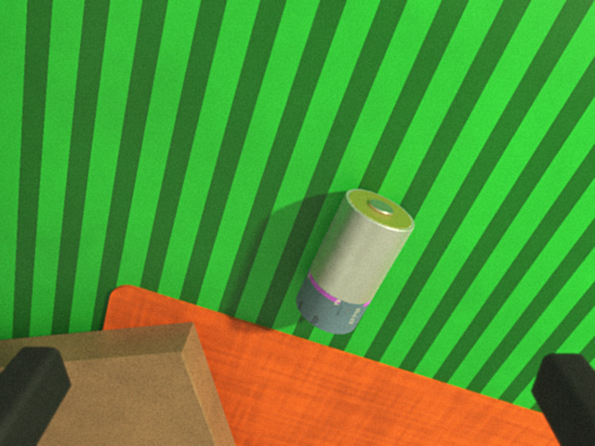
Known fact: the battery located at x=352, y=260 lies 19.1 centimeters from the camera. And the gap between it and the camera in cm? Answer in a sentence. Along the camera's viewing axis, the battery located at x=352, y=260 is 19.1 centimeters out.
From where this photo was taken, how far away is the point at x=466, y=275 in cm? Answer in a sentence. Measured from the camera, the point at x=466, y=275 is 23 centimeters away.
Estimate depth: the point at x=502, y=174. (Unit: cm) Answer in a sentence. The point at x=502, y=174 is at a depth of 20.4 centimeters.
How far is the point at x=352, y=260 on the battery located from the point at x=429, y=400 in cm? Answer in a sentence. The distance from the point at x=352, y=260 on the battery to the point at x=429, y=400 is 13.4 centimeters.
